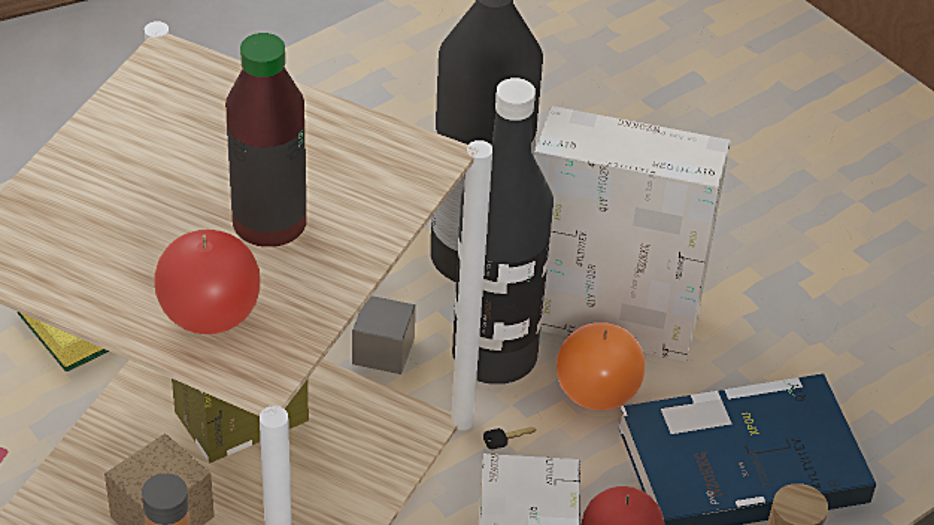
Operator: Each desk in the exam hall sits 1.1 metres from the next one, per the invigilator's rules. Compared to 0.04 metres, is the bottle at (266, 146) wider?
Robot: Yep
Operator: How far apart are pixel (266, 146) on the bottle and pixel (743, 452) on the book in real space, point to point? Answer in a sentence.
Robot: Measured in 3D, the distance from pixel (266, 146) on the bottle to pixel (743, 452) on the book is 0.55 metres.
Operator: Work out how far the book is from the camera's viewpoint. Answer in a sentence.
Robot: In camera coordinates, the book has a depth of 1.76 metres.
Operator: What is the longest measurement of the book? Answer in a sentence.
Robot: Along its longest axis, the book measures 0.19 metres.
